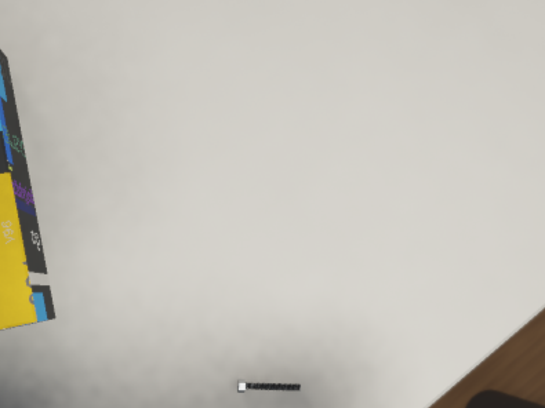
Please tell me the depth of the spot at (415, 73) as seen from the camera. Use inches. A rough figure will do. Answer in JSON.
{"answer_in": 11}
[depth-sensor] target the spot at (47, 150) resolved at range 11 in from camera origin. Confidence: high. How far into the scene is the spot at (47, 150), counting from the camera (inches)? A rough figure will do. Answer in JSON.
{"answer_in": 11}
